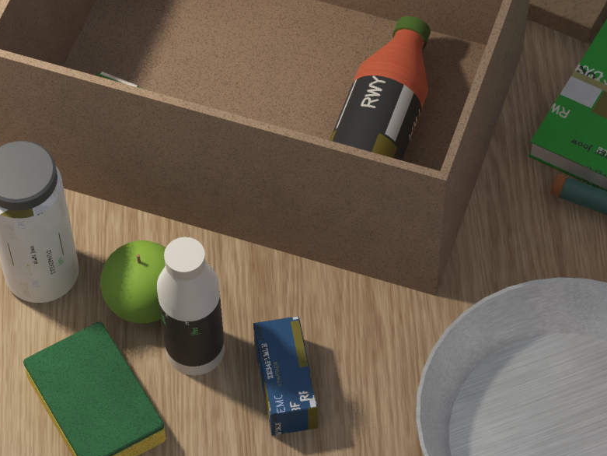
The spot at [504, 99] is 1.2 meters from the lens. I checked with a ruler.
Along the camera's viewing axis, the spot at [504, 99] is 1.2 meters out.
